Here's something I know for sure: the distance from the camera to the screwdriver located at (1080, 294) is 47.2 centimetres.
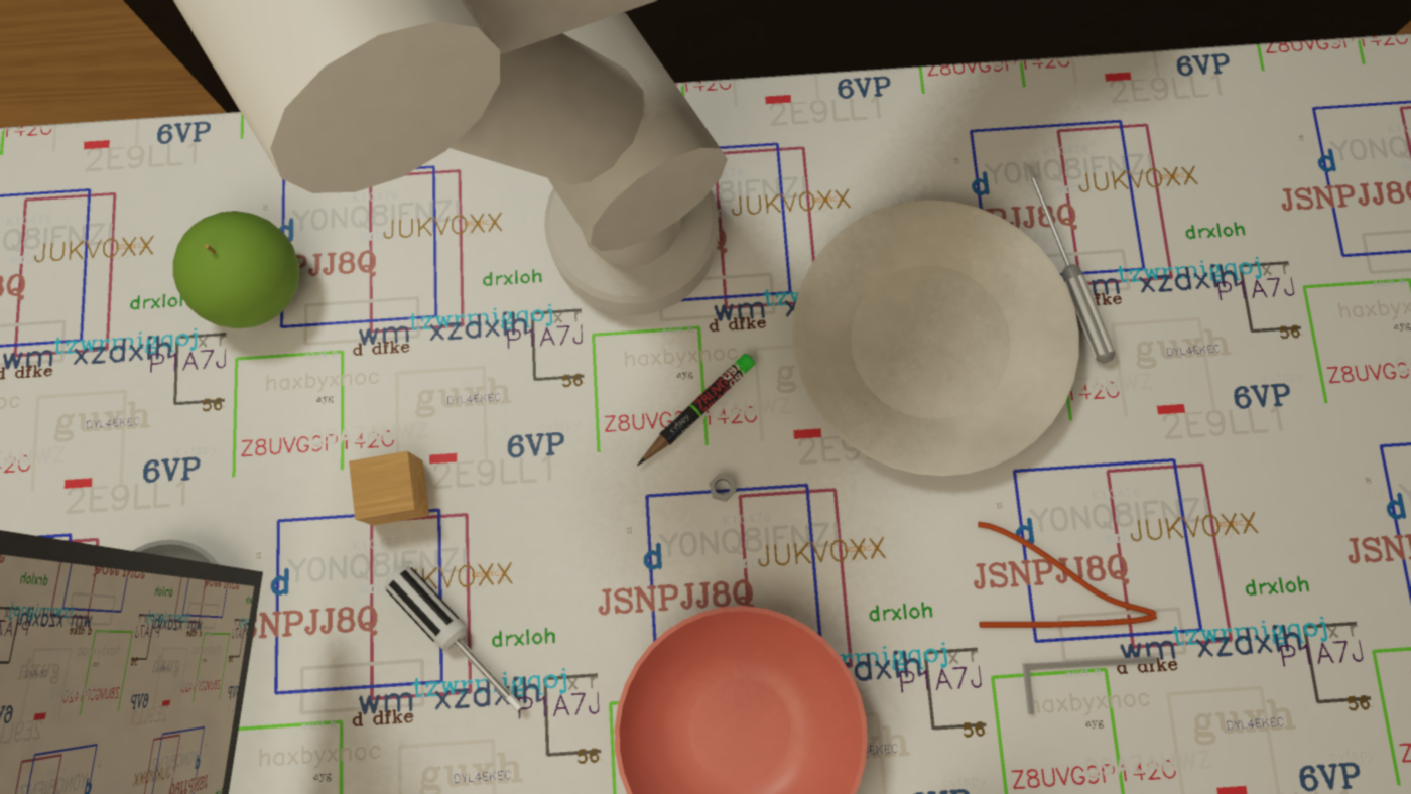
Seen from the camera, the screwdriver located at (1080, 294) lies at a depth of 47.2 centimetres.
